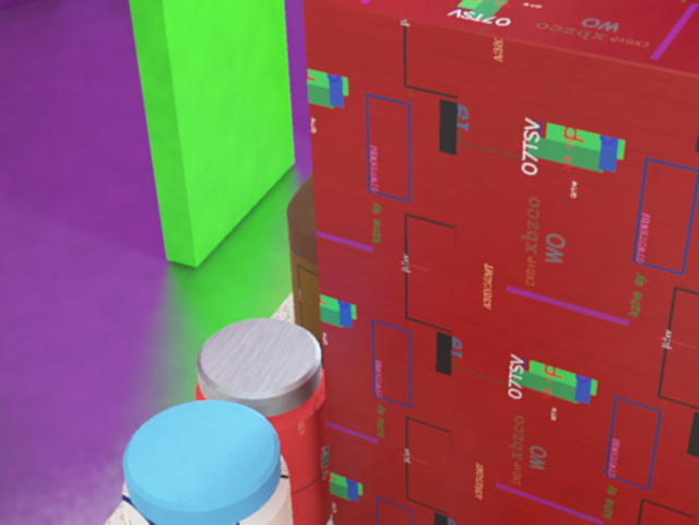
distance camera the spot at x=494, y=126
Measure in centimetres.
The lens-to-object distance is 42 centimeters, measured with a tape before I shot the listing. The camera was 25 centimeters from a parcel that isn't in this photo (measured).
42 centimeters
